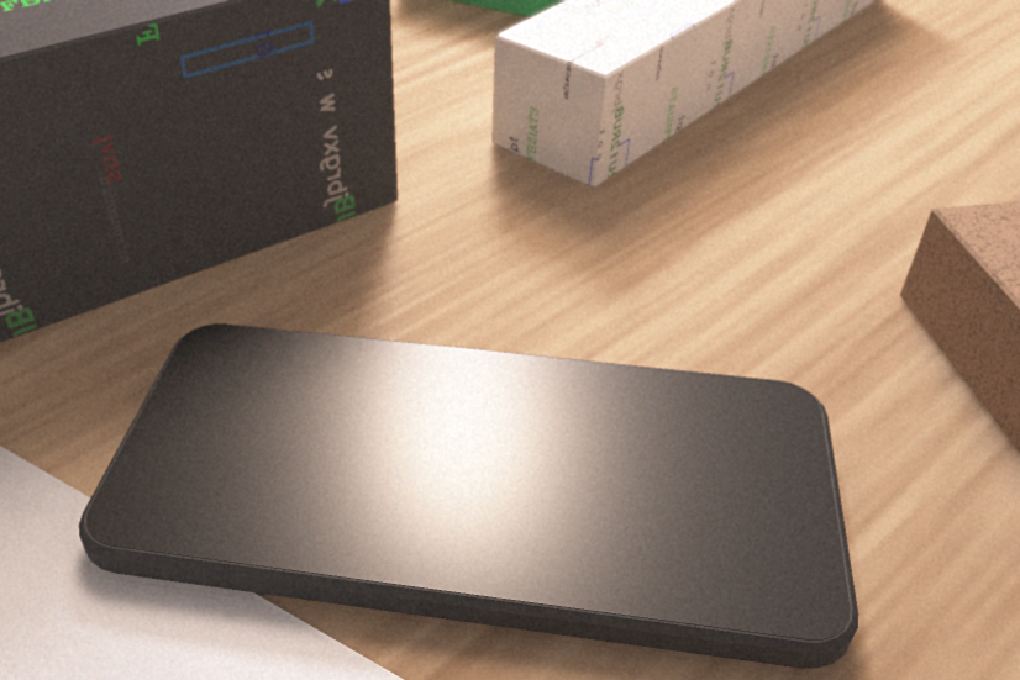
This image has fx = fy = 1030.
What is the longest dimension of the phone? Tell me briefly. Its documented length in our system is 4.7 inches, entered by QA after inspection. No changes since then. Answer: 4.7 inches.
